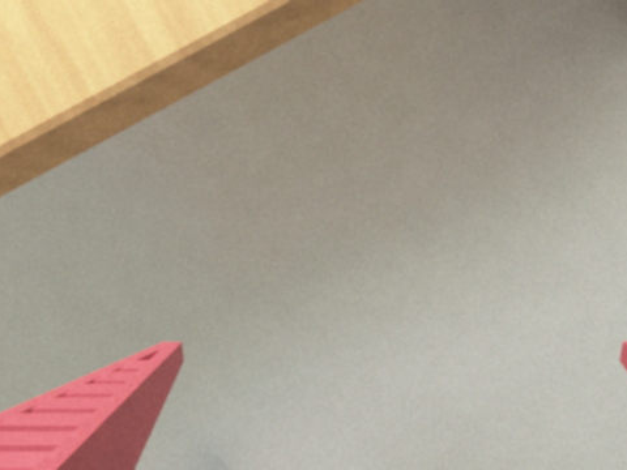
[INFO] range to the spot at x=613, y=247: 895 millimetres
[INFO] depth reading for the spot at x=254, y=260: 932 millimetres
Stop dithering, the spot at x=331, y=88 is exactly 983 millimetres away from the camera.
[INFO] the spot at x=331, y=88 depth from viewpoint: 983 millimetres
